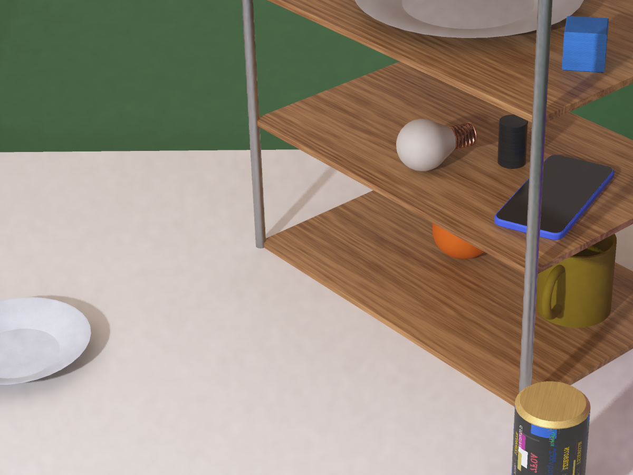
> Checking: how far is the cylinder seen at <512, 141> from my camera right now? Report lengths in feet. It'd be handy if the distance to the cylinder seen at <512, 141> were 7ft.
Close to 5ft.
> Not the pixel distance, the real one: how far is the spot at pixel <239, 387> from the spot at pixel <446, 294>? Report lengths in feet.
1ft
